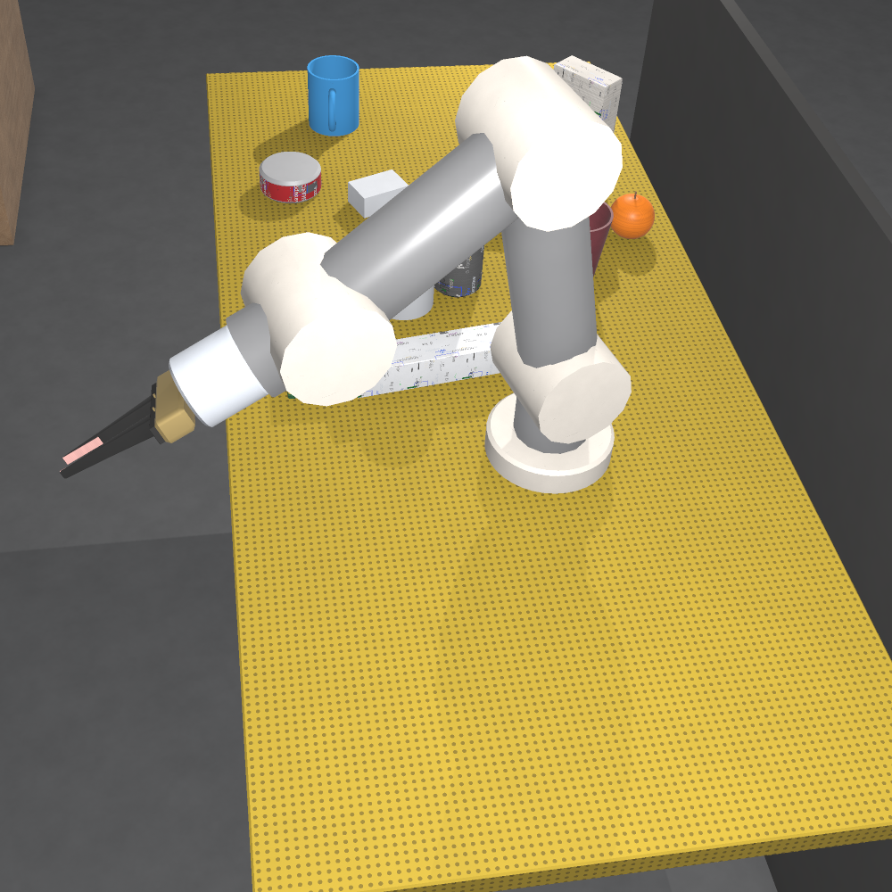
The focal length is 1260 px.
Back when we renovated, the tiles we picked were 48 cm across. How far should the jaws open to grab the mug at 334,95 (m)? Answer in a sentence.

My estimate is 0.07 m.

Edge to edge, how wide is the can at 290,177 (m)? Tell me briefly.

Around 0.08 m across.

